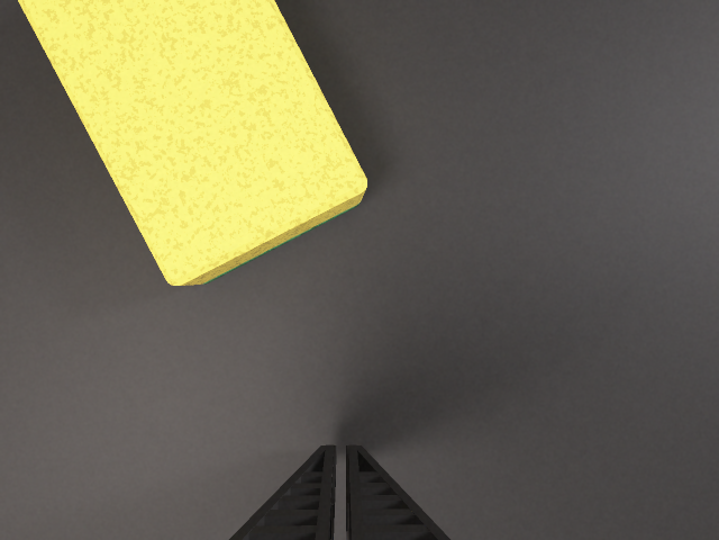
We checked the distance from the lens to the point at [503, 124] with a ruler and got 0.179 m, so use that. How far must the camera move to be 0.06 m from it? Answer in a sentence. Going by the figure you gave, it's 0.119 m.
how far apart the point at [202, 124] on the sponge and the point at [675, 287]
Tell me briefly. 0.189 m
